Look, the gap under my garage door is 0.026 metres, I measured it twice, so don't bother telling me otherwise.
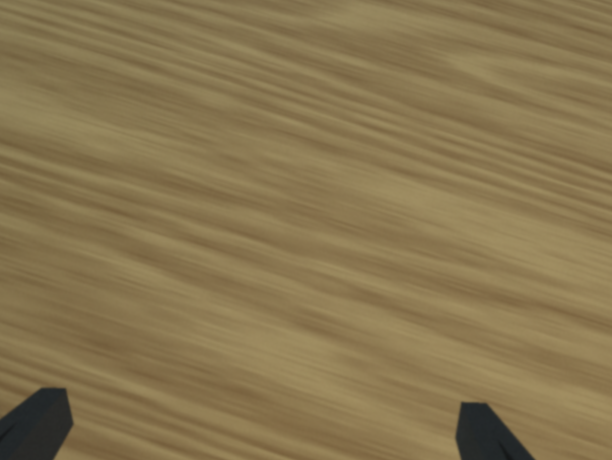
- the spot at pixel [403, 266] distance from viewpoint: 0.211 metres
